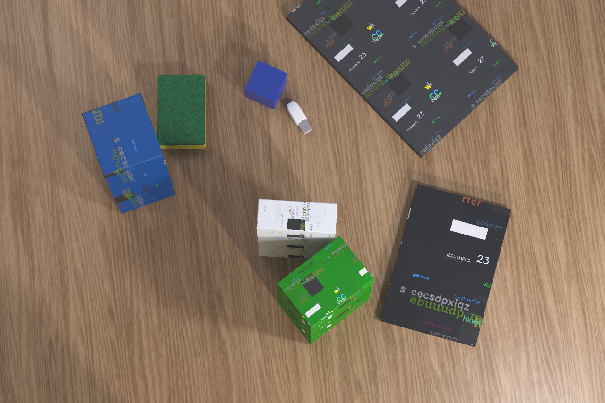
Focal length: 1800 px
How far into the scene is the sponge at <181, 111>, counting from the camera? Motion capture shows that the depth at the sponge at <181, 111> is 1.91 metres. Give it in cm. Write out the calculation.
Distance from the camera ~ 191.0 cm (your figure)
So the depth is 191.0 cm.
